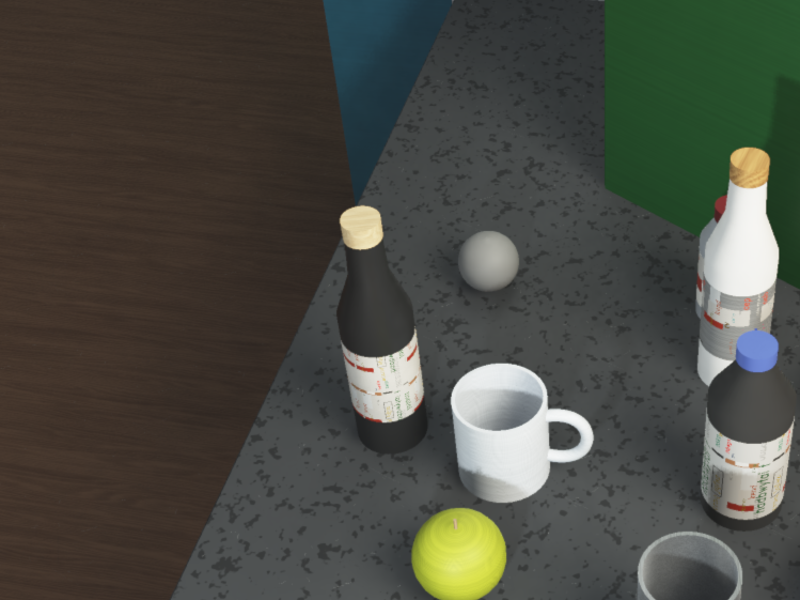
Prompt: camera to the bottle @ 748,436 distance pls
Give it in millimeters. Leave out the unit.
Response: 1040

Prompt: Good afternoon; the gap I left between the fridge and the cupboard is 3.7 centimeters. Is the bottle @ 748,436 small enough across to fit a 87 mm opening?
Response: yes

